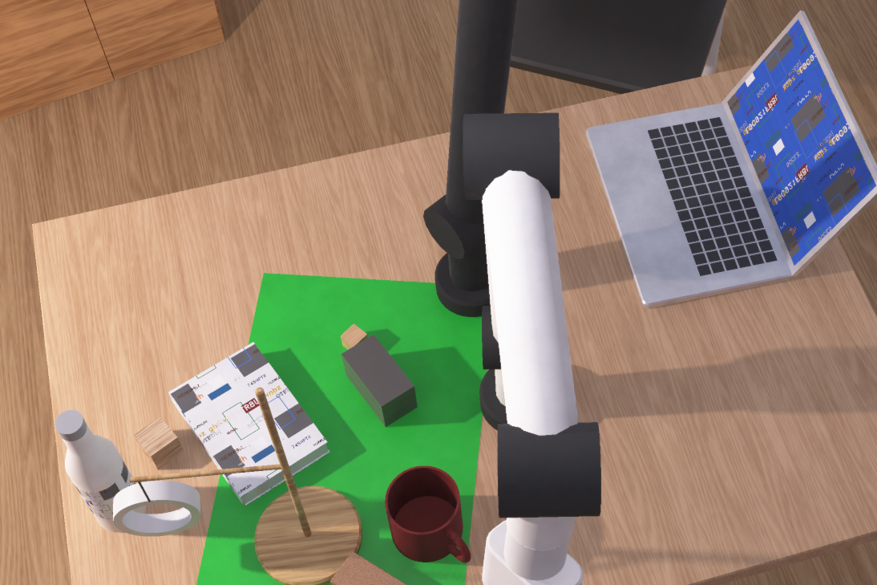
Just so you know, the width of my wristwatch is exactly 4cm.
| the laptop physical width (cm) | 36 |
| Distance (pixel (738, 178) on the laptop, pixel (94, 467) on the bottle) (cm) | 96 |
